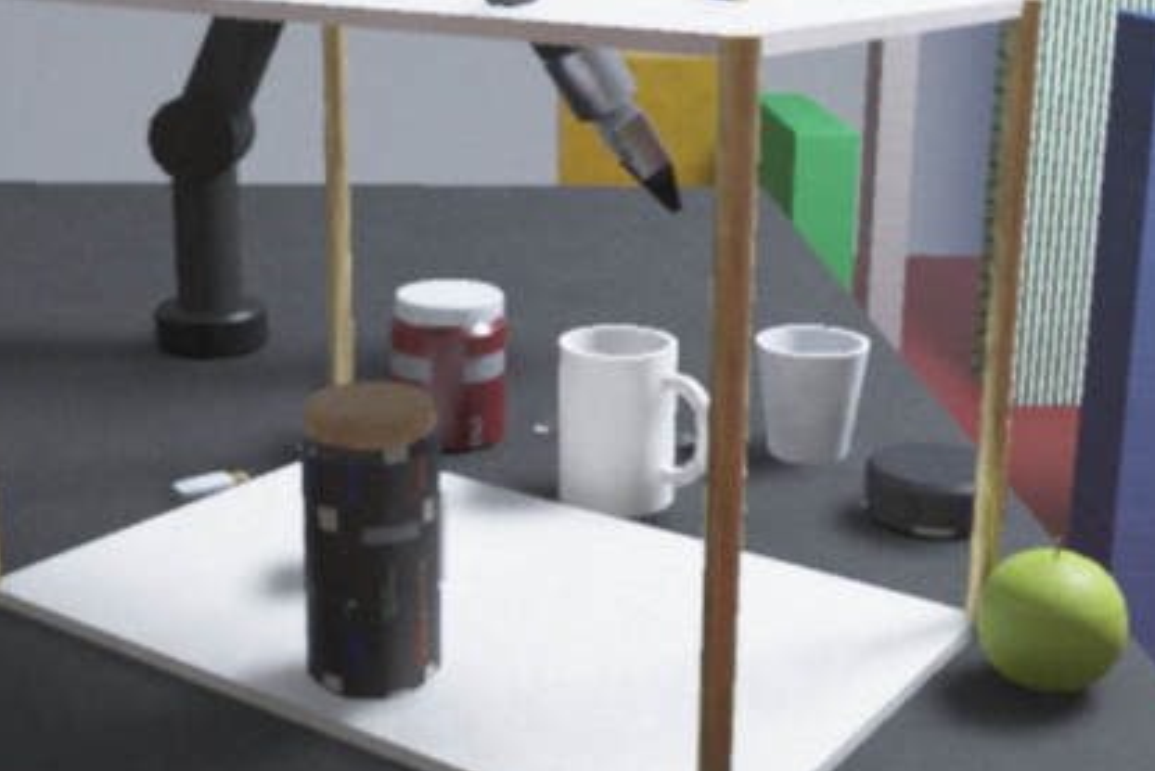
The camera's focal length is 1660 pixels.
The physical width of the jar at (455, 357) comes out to 7.3 cm.
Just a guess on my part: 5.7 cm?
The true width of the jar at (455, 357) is 7.3 cm.
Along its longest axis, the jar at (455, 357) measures 11.2 cm.
